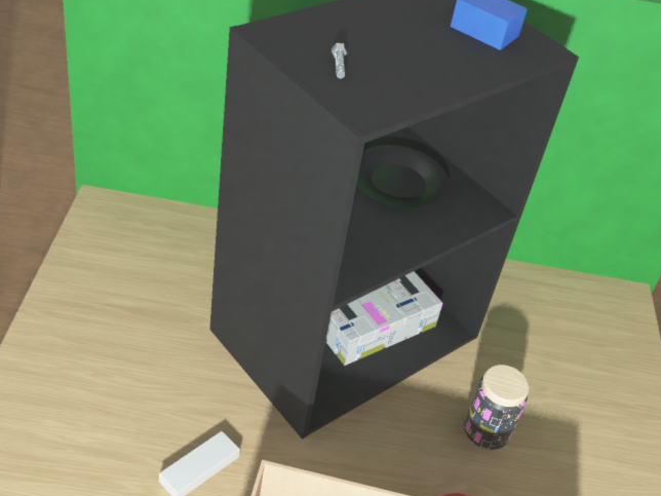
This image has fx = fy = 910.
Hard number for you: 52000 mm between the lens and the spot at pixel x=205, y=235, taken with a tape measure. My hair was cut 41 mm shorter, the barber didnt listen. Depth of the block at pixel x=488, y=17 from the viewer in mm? 1142 mm.
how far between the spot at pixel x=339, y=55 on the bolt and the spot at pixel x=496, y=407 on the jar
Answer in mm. roughly 562 mm
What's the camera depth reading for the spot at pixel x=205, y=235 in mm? 52000 mm can't be right. It looks like about 1639 mm.
